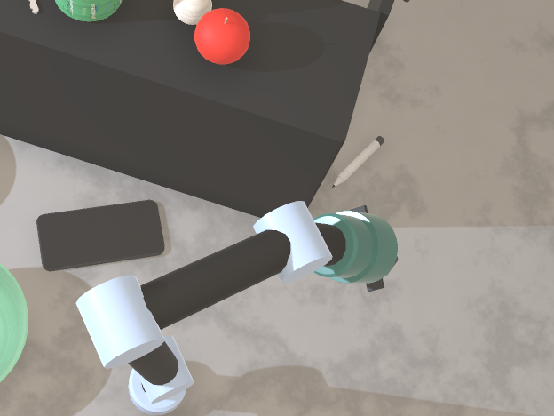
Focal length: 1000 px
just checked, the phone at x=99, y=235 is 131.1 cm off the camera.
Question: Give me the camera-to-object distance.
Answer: 131.1 cm

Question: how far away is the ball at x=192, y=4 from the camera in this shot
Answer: 108.1 cm

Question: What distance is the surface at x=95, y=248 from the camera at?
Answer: 130.4 cm

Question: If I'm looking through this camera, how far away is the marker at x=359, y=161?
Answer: 140.6 cm

